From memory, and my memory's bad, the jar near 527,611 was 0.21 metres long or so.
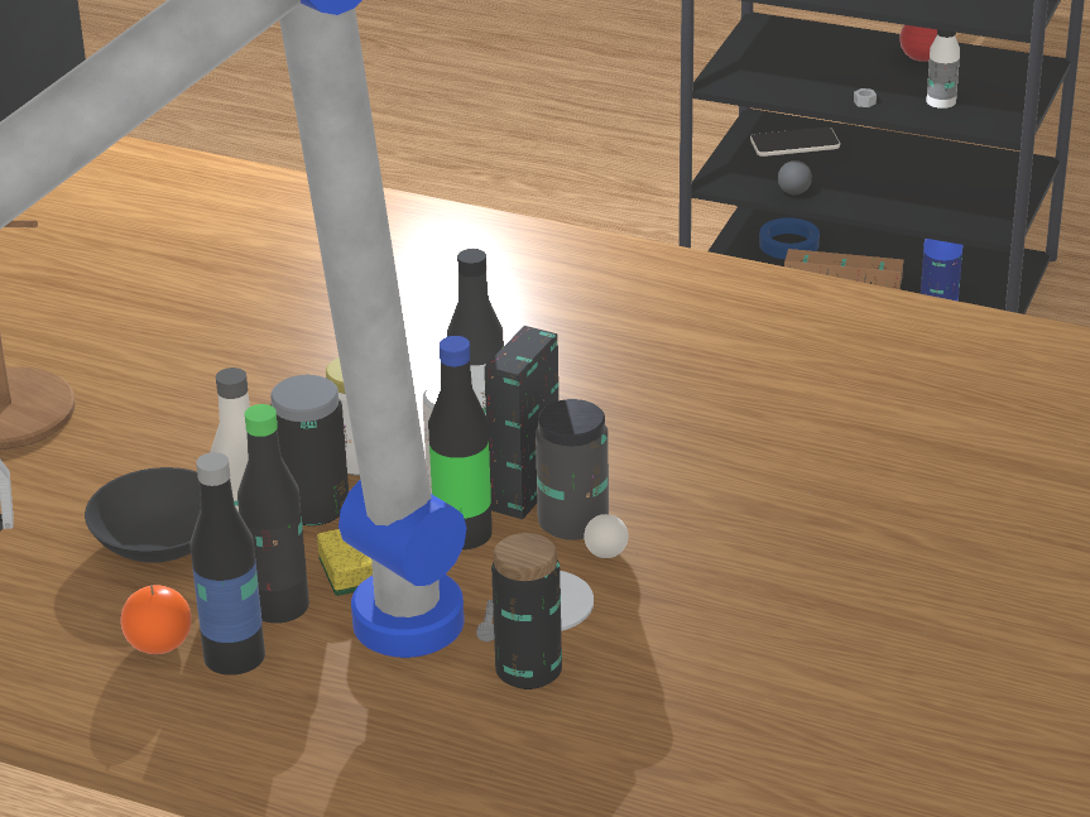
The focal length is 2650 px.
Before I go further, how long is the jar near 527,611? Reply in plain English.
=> The longest visible dimension of the jar near 527,611 is 0.15 metres.
